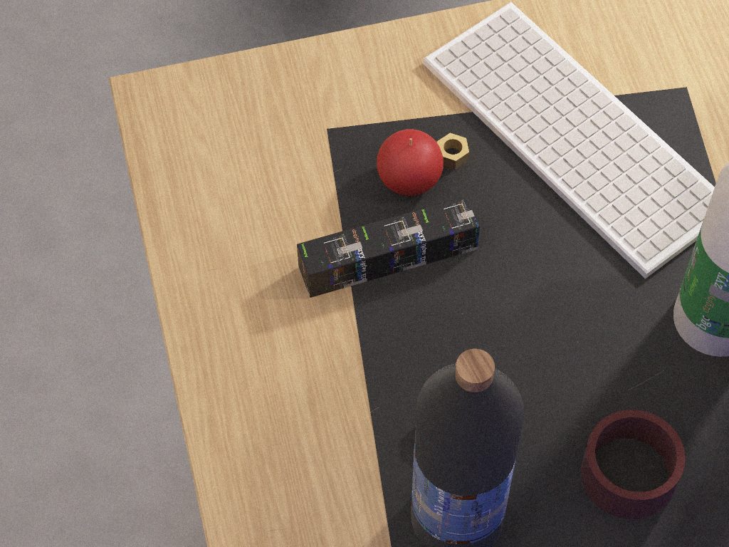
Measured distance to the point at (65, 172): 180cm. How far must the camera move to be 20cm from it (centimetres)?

160cm

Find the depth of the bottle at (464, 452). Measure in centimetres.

90cm

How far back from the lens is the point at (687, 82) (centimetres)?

126cm

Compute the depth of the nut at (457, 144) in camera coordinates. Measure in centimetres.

122cm

